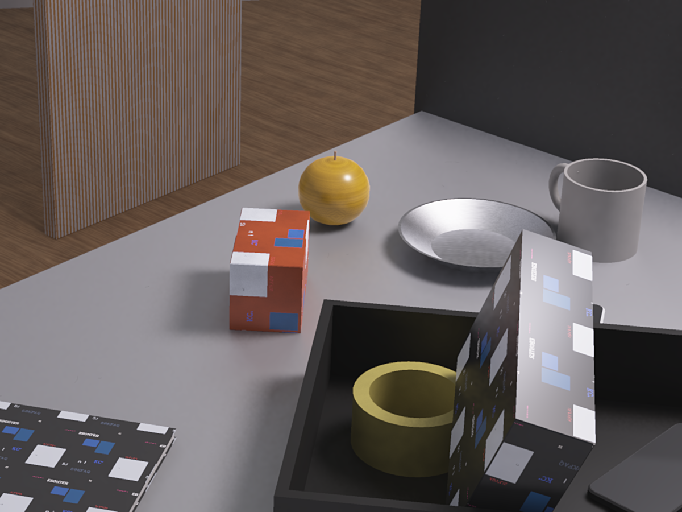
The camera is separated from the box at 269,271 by 146 cm.
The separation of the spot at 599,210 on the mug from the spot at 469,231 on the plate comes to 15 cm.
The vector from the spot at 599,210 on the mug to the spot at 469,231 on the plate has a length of 15 cm.
